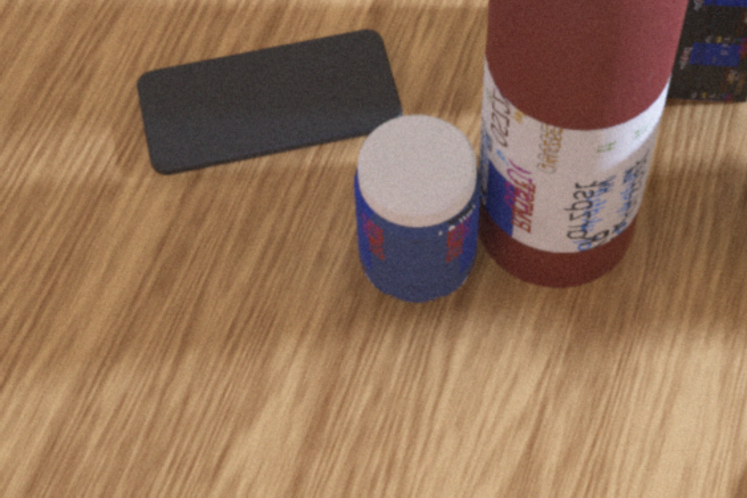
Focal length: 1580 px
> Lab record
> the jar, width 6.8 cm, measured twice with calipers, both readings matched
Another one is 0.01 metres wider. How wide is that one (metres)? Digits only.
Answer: 0.078
